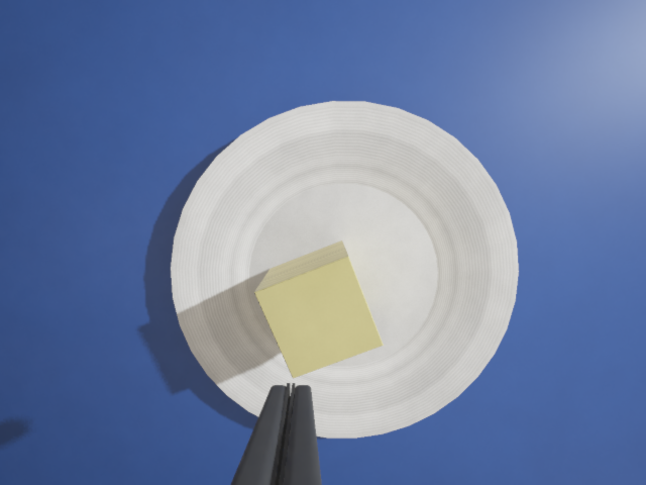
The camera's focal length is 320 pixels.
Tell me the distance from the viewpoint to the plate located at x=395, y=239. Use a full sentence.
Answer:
The camera is separated from the plate located at x=395, y=239 by 22.9 centimeters.
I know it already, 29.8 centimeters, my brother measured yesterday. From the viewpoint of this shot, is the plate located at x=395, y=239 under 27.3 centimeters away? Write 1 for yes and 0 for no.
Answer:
0
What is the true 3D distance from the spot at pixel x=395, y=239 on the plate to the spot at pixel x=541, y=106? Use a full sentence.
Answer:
The Euclidean distance from the spot at pixel x=395, y=239 on the plate to the spot at pixel x=541, y=106 measures 17.7 centimeters.
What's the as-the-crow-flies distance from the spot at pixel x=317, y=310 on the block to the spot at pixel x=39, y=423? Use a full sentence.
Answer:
Between the spot at pixel x=317, y=310 on the block and the spot at pixel x=39, y=423, the distance is 34.4 centimeters.
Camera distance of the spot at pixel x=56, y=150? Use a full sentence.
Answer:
The depth of the spot at pixel x=56, y=150 is 28.9 centimeters.
